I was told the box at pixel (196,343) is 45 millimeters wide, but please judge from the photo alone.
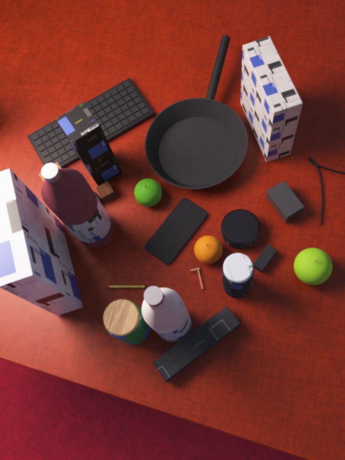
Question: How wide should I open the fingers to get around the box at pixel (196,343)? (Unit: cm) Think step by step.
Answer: Distance from the camera ~ 97.9 cm
Endpoints: (189, 334), (204, 353)
Size in pixels = sqrt((204 - 189)**2 + (353 - 334)**2) = 24 px
Focal length ~ 480 px
Real size = distance from the camera * size in pixels / focal length = 97.9 * 24 / 480 = 4.9 cm
